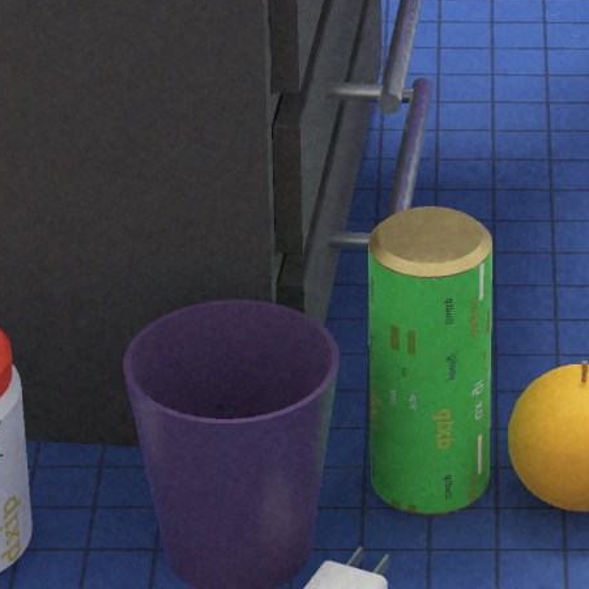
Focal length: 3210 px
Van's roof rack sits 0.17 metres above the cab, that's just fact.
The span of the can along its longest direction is 0.14 metres.
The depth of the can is 1.37 metres.
